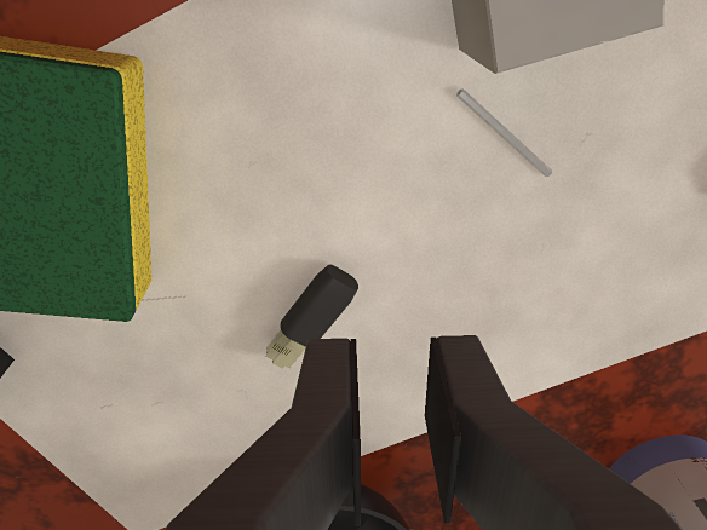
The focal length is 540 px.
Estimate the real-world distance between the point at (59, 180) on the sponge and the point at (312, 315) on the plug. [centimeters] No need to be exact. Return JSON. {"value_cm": 10}
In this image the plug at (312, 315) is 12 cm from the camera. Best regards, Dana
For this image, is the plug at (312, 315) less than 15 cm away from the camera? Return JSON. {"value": true}
